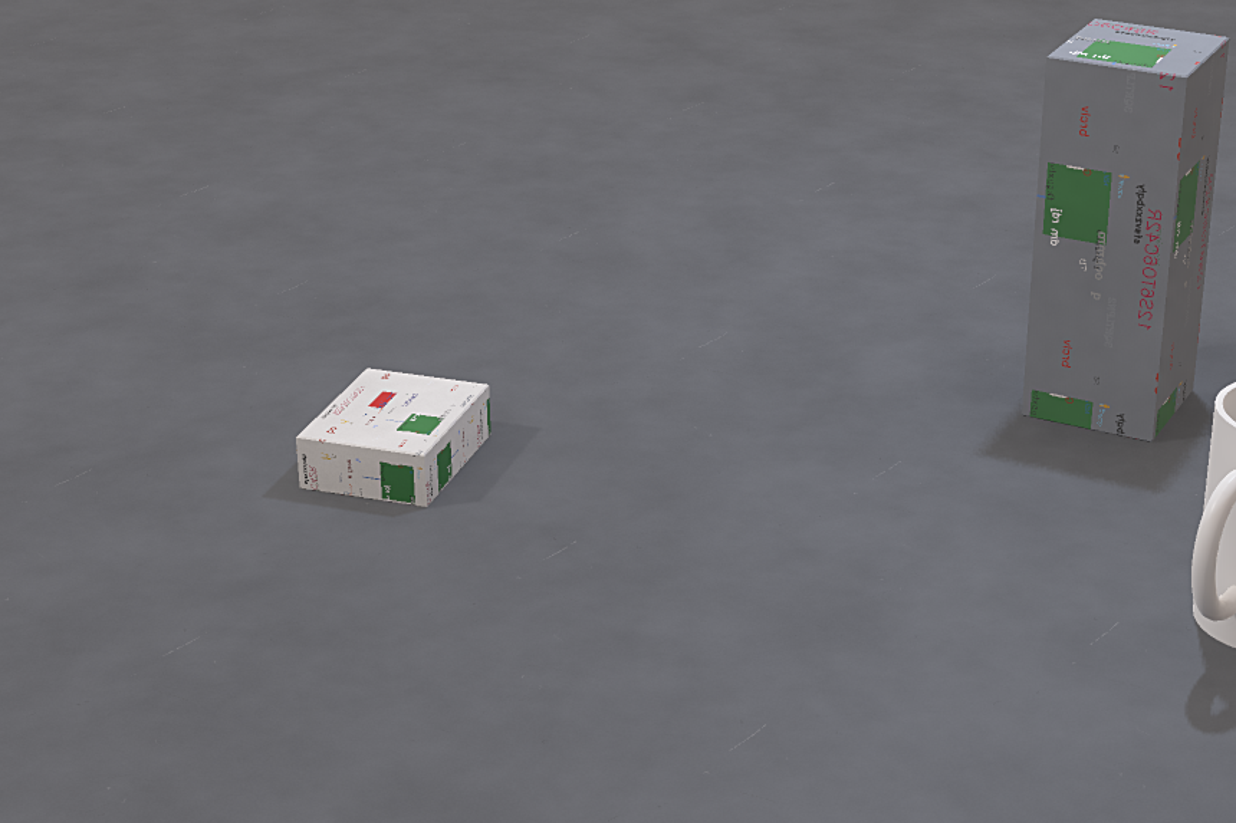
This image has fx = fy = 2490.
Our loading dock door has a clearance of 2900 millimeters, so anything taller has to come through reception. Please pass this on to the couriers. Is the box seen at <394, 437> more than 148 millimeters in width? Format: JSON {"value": false}
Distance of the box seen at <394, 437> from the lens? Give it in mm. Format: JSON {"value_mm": 1200}
